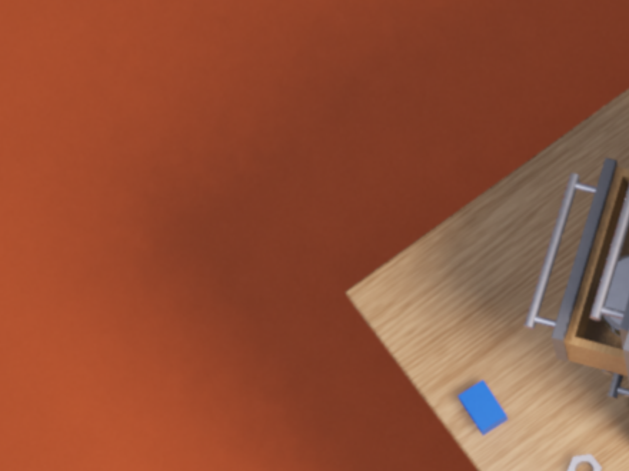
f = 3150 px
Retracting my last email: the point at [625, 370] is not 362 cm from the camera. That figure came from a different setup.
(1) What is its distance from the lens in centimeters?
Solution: 312
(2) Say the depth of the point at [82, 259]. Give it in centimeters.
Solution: 440
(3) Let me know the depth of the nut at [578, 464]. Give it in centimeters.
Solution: 333
